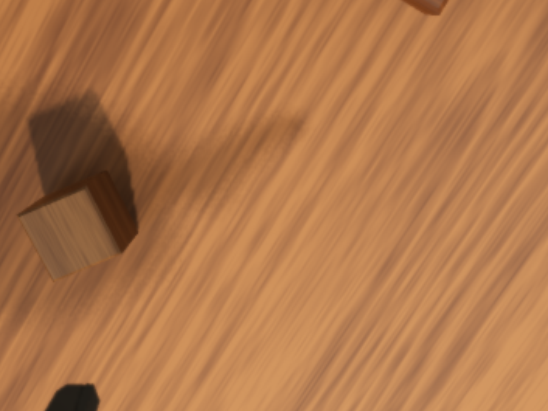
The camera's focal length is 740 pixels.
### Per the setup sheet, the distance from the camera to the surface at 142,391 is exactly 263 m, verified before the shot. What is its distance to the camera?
About 263 mm, going by the photo. Is 263 m a typo?

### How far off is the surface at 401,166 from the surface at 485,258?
43 mm

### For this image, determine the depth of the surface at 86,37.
231 mm

